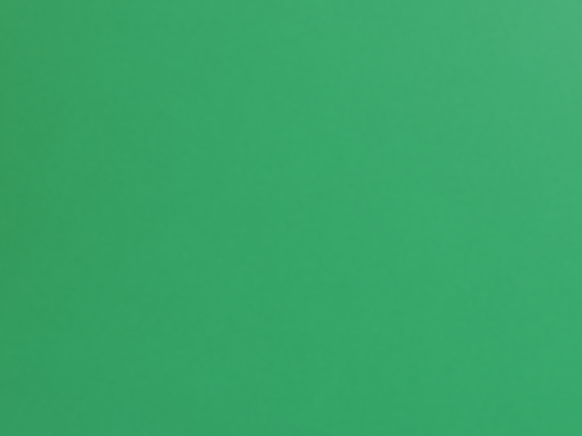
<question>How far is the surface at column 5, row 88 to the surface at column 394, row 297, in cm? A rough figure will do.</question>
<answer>9 cm</answer>
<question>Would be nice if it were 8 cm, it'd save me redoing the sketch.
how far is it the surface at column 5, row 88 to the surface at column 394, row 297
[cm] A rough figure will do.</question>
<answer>9 cm</answer>
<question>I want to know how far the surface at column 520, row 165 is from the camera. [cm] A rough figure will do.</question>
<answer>21 cm</answer>
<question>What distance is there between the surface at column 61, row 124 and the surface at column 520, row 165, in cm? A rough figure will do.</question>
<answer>10 cm</answer>
